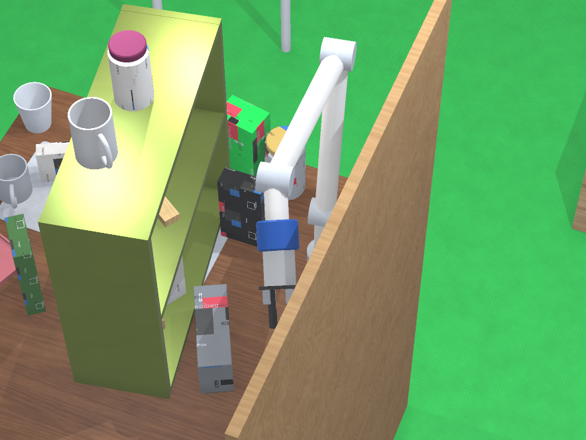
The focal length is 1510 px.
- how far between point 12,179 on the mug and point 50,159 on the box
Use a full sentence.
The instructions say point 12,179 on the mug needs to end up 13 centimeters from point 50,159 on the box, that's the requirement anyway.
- As the crow flies, point 12,179 on the mug to point 50,159 on the box is 11 centimeters.
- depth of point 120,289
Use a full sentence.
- Relative to the camera, point 120,289 sits at a depth of 255 centimeters.
